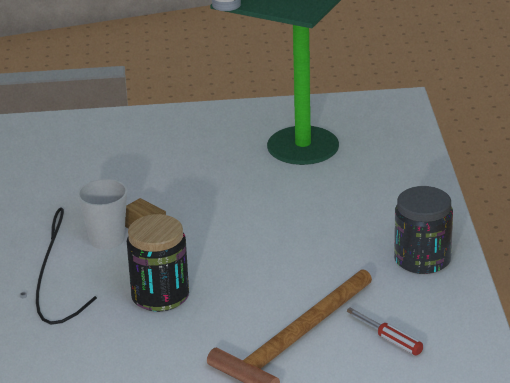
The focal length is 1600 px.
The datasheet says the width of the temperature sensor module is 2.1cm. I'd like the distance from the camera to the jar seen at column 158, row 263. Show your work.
True span ≈ 8.4 cm
Edges: (128, 265), (186, 260)
Span in the image = √((186 - 128)² + (265 - 260)²) = 58 px
Distance from the camera = focal length · true span / span in the image = 1600 · 8.4 / 58 = 231.7 cm
